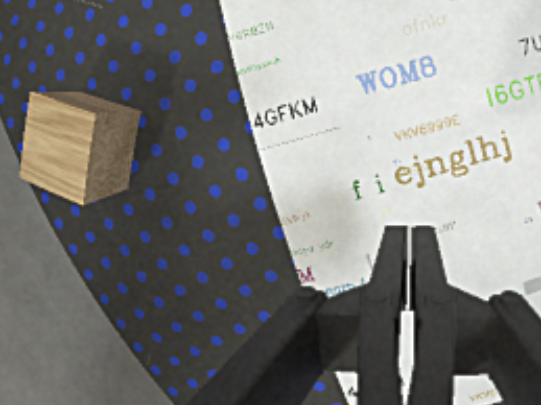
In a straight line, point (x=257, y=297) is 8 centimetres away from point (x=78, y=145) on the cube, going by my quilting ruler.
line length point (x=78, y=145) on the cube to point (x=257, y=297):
8 centimetres
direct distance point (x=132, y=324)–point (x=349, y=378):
9 centimetres
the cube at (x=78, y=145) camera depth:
14 centimetres
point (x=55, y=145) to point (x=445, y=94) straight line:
13 centimetres
